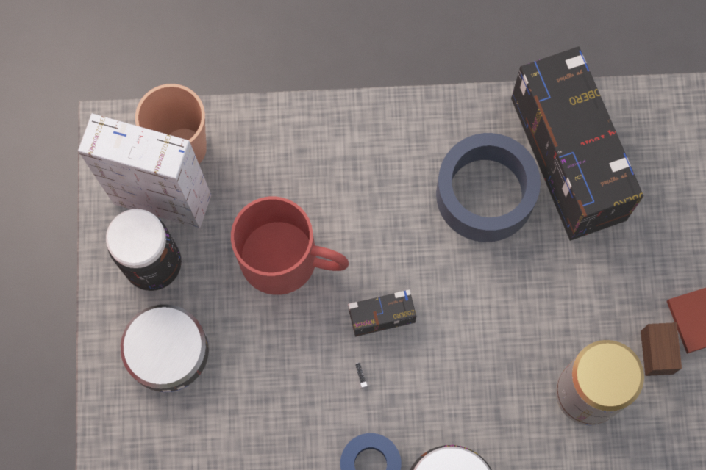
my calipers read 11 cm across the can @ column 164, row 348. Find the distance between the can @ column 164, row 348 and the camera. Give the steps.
Physical size = 11.0 cm (given)
Edges: (133, 317), (196, 379)
Apparent size = sqrt((196 - 133)^2 + (379 - 317)^2) = 88 px
Focal length ≈ 1340 px
Depth = focal length * physical size / apparent size = 1340 * 11.0 / 88 = 167.5 cm
